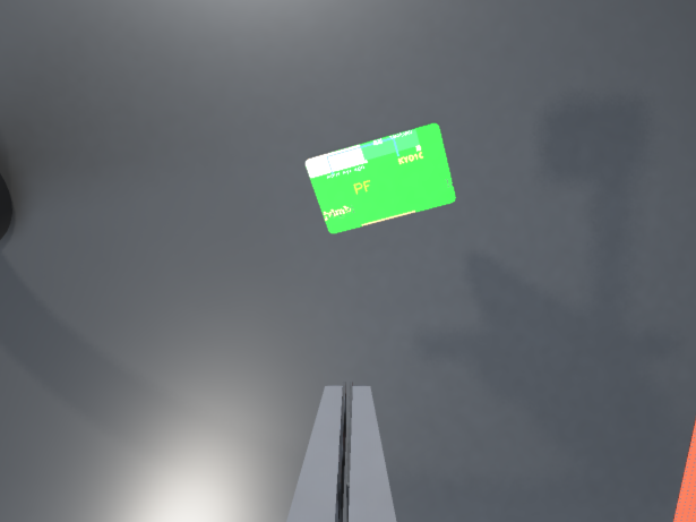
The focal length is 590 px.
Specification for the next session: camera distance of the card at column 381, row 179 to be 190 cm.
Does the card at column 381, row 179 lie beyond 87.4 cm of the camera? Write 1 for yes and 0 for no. 0
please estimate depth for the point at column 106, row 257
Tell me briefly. Close to 40.9 cm.
